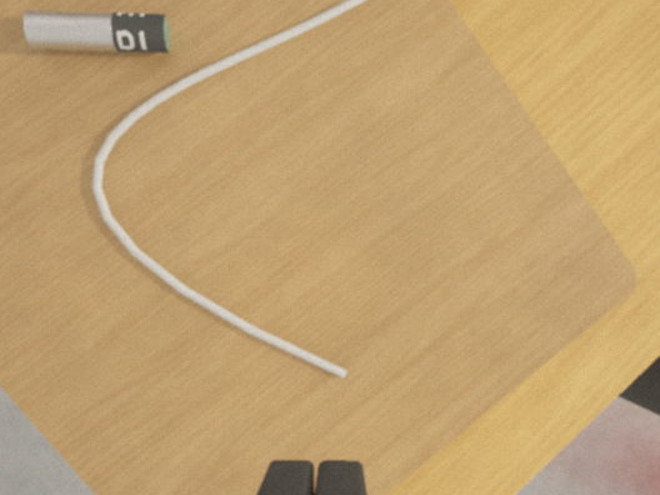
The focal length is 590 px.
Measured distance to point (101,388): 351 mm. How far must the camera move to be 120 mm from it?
231 mm
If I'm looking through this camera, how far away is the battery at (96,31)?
roughly 329 mm
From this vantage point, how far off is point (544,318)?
roughly 374 mm
